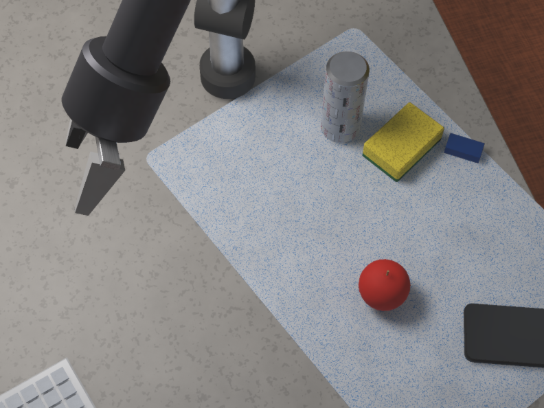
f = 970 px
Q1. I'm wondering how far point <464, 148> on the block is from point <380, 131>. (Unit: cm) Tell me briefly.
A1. Close to 11.3 cm.

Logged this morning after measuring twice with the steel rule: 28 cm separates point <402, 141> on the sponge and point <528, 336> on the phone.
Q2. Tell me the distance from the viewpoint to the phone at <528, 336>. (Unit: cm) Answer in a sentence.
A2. It's 109.5 cm away.

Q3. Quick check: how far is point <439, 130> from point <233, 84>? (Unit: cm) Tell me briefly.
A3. 26.5 cm

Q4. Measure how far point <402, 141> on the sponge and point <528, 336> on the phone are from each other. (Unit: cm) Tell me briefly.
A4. 28 cm

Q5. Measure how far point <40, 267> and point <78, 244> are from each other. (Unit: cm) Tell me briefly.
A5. Straight line: 5.1 cm.

